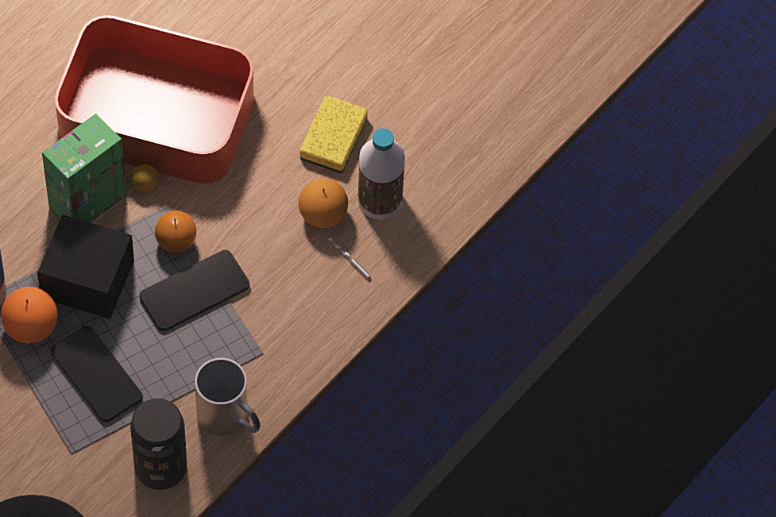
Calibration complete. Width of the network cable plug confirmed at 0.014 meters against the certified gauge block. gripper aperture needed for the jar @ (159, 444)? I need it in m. around 0.07 meters
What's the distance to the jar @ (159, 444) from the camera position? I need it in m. around 4.26 meters
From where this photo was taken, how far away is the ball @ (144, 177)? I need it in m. around 4.59 meters
